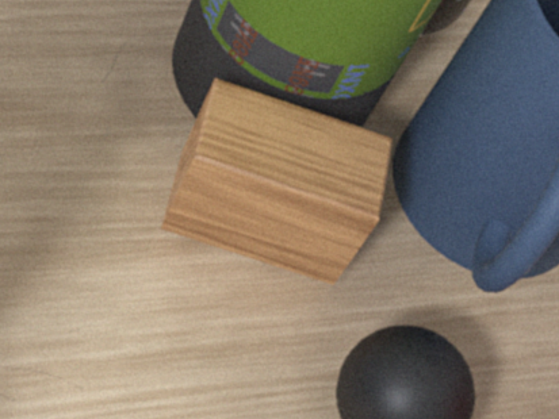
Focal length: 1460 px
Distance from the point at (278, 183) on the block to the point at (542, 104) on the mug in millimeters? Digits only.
84
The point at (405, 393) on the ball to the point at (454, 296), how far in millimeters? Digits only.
80
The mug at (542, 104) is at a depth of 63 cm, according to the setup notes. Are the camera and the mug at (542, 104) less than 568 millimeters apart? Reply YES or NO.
NO
